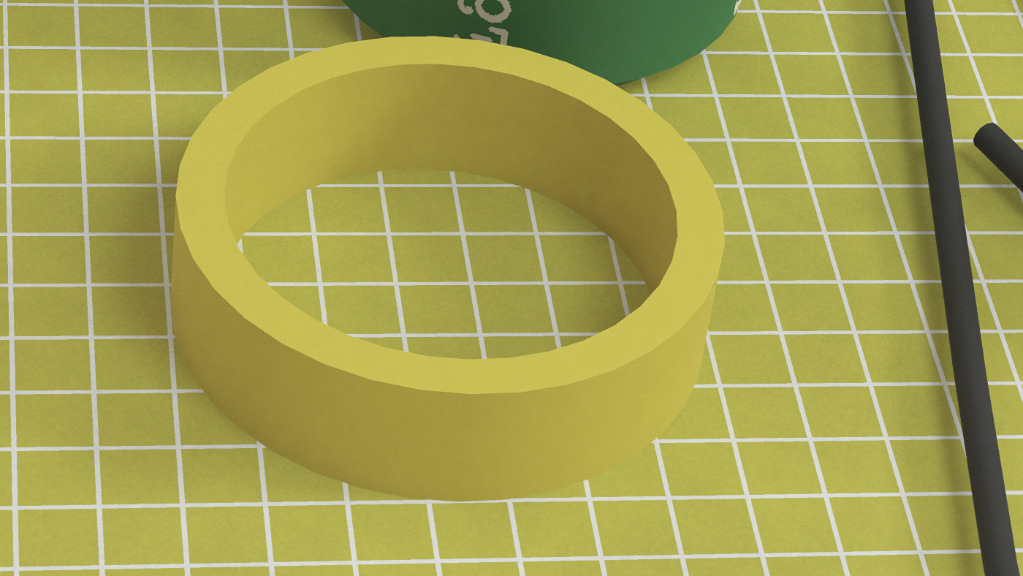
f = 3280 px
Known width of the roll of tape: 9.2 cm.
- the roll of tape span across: 9.2 cm.
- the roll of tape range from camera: 52.8 cm.
